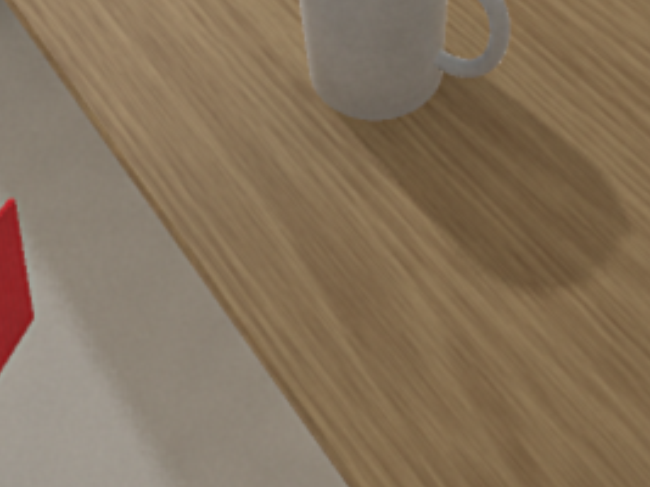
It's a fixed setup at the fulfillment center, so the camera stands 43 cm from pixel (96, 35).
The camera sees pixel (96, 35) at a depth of 43 cm.
